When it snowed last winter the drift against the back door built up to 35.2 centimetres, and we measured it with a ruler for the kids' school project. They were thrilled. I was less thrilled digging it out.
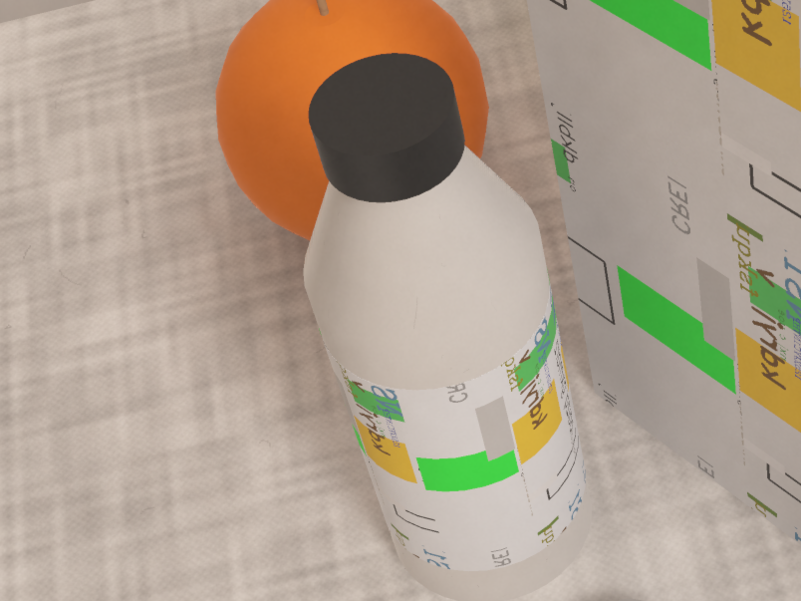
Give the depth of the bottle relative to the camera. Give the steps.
Actual size ≈ 5.2 cm
Edges: (330, 364), (551, 290)
Apparent size = √((551 − 330)² + (364 − 290)²) = 233 px
Focal length ≈ 1840 px
Depth = focal length × actual size / apparent size = 1840 × 5.2 / 233 = 41.1 cm
